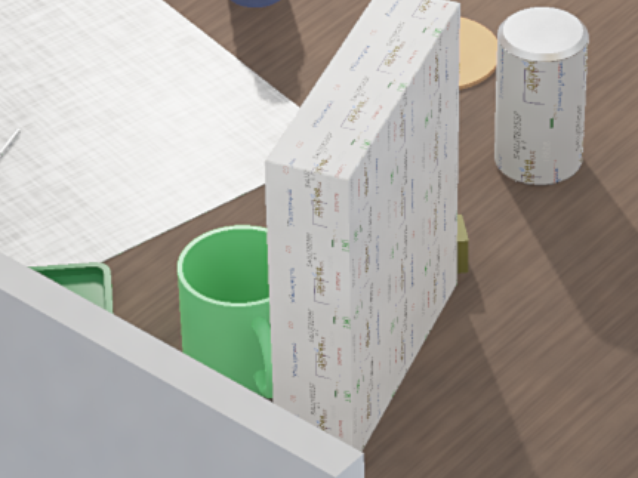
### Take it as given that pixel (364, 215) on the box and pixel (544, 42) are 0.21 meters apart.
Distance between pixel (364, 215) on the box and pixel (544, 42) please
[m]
0.21

